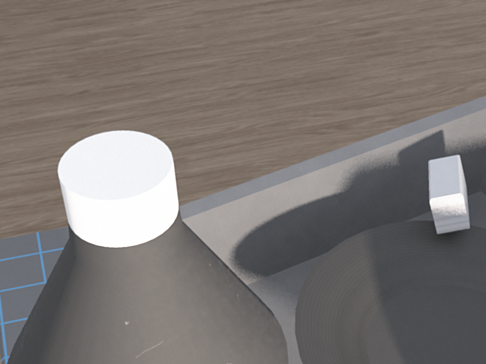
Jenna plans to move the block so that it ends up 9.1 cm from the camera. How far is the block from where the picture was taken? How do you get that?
Real size ≈ 2.2 cm
Opposite edges: (430, 197), (466, 191)
Size in pixels = √((466 − 430)² + (197 − 191)²) = 36 px
Focal length ≈ 1090 px
Depth = focal length × real size ÷ size in pixels = 1090 × 2.2 ÷ 36 = 66.6 cm
